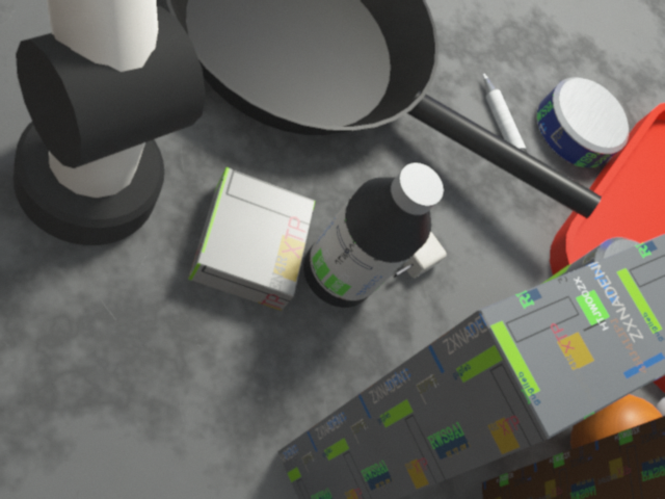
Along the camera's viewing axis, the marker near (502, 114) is 29.5 inches out.
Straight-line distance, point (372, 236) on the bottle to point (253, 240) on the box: 3.7 inches.
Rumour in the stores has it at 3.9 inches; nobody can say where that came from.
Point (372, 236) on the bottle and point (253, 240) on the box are 3.7 inches apart.
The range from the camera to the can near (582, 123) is 29.6 inches.
